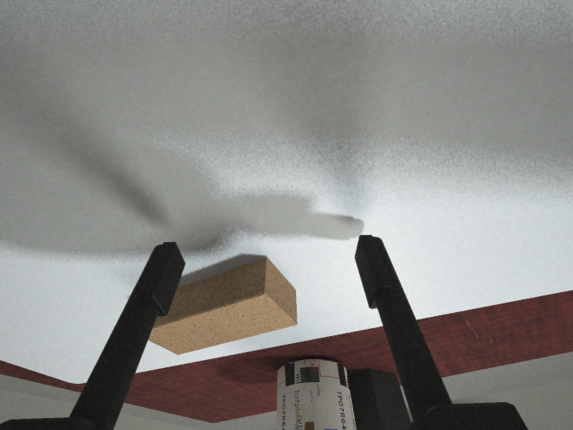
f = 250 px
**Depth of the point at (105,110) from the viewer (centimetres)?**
9.5 centimeters

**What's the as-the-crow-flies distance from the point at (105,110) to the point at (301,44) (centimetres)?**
7.7 centimeters

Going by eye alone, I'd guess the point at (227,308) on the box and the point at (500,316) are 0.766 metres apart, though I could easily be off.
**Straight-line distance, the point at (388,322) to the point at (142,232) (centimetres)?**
12.9 centimeters

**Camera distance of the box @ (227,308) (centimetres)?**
14 centimeters

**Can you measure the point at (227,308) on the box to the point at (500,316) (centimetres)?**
21.9 centimeters

